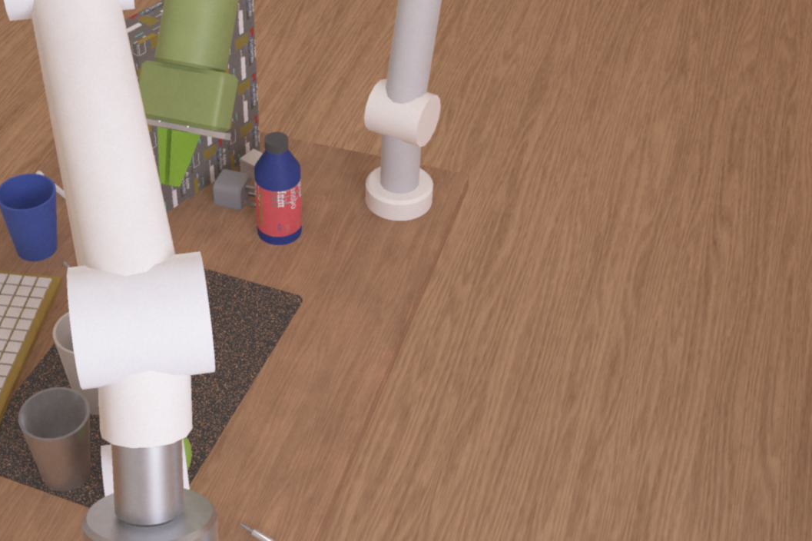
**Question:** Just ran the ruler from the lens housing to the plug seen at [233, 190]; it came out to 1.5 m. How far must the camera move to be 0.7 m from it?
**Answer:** 0.8 m.

